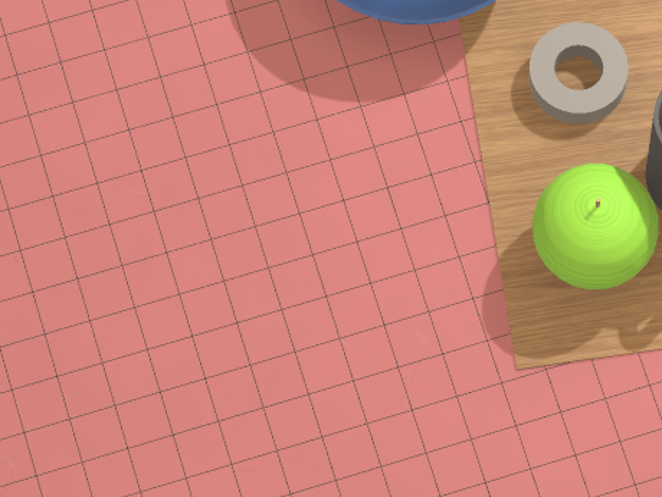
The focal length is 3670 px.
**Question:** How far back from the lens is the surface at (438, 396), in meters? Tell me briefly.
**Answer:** Roughly 2.33 metres from the viewpoint.

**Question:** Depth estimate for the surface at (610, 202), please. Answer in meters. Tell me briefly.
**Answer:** Approximately 2.29 metres.

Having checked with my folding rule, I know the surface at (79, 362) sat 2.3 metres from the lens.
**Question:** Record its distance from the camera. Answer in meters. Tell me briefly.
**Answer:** Based on your figure, 2.3 metres.

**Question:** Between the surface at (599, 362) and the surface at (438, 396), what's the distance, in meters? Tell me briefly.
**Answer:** Straight line: 0.1 metres.

